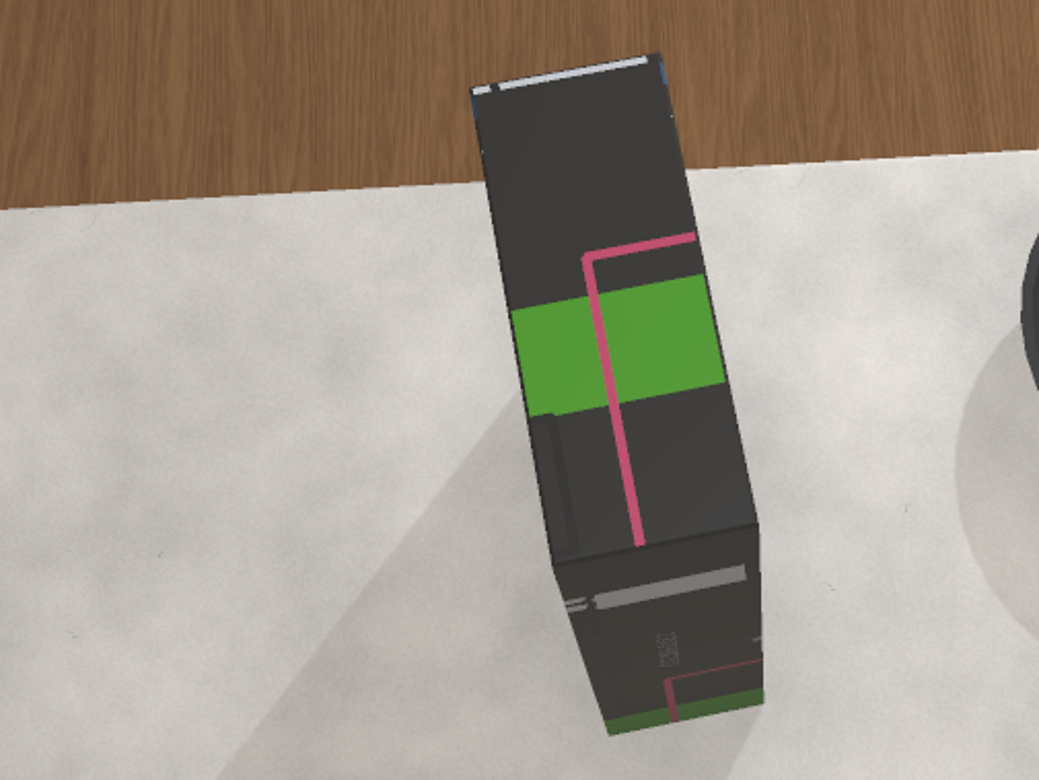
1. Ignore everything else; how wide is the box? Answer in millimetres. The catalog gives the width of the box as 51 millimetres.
51 millimetres wide.
